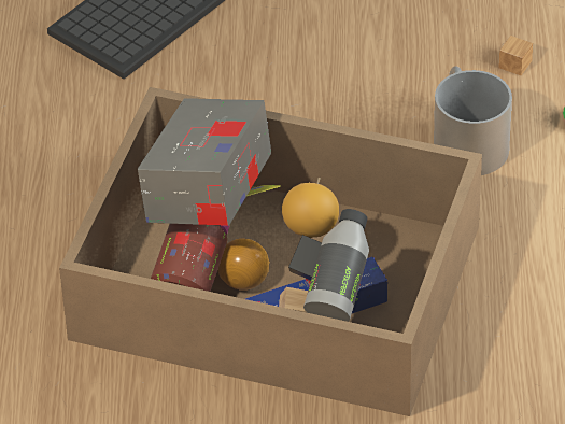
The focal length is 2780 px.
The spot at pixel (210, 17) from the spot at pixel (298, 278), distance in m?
0.46
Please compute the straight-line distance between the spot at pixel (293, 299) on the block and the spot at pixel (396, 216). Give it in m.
0.23
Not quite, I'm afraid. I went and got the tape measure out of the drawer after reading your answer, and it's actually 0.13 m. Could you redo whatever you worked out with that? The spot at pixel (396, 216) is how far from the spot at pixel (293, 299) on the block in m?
0.13
